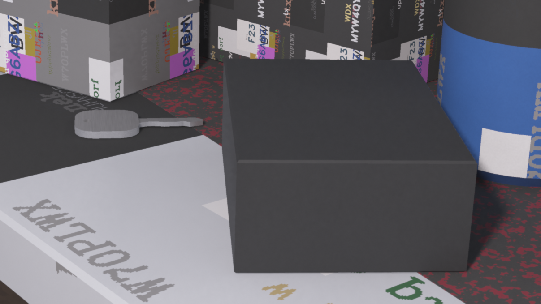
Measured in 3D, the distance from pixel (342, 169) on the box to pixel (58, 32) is 222 mm.
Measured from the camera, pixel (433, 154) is 387 mm away.
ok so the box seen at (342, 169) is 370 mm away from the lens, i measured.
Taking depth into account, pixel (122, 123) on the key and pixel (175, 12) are 82 mm apart.
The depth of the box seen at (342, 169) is 370 mm.
